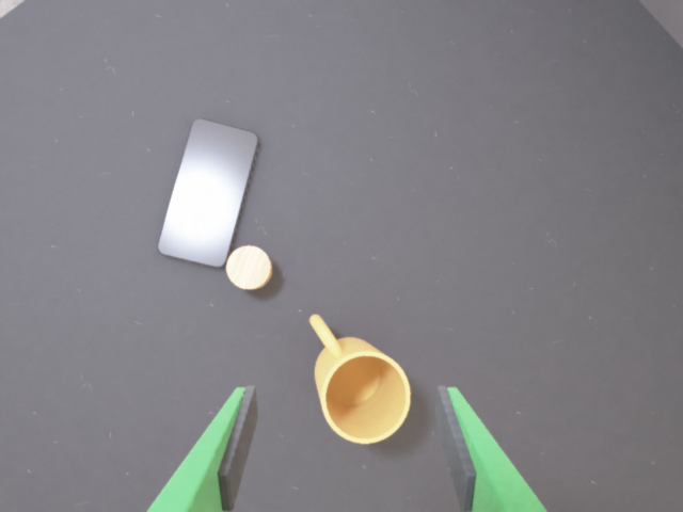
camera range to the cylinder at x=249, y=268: 40.2cm
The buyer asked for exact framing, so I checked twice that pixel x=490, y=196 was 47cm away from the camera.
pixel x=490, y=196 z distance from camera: 47cm
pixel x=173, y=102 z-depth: 44.2cm
